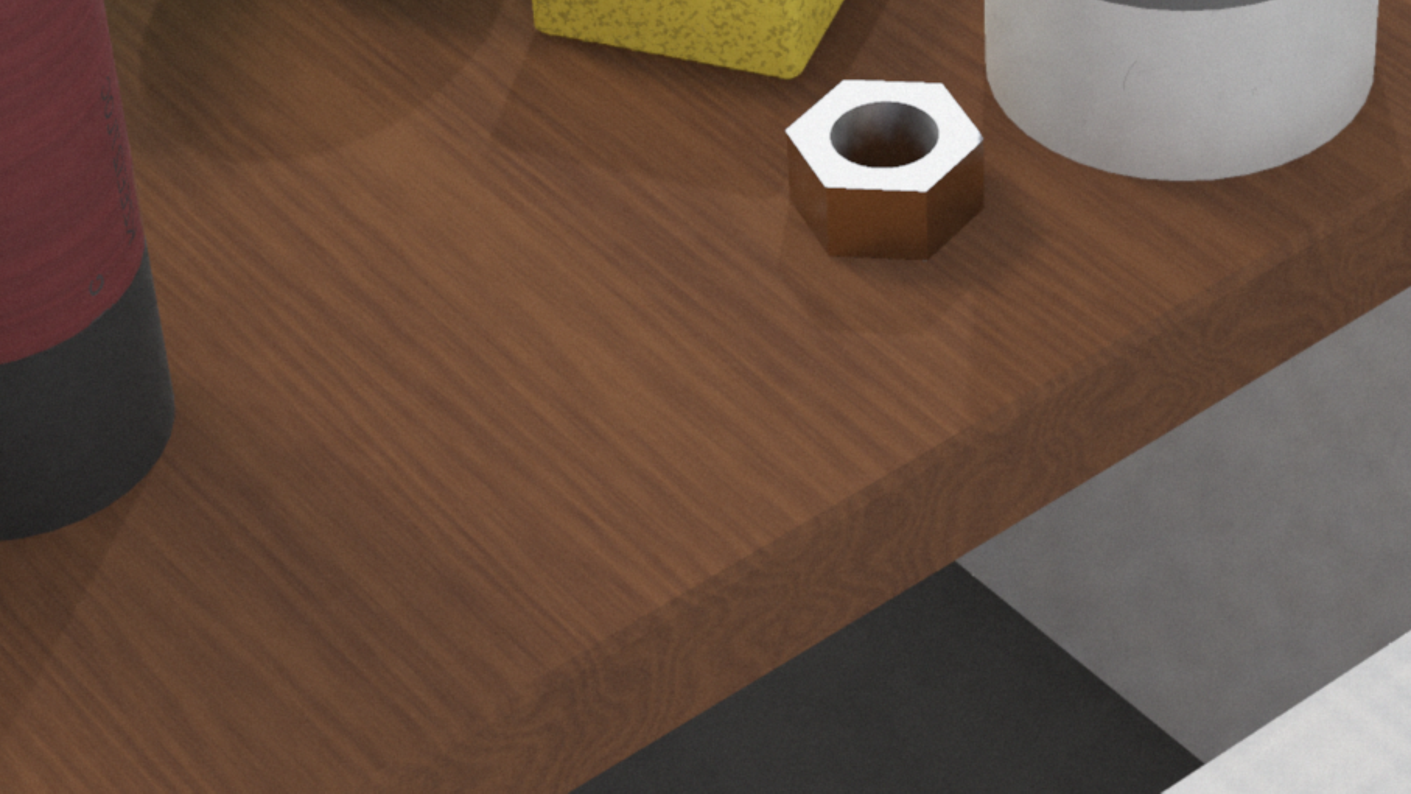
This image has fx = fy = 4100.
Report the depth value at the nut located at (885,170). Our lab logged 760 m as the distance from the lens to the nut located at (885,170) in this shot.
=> About 757 millimeters, going by the photo. Is 760 m a typo?
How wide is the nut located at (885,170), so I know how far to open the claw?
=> 36 millimeters.
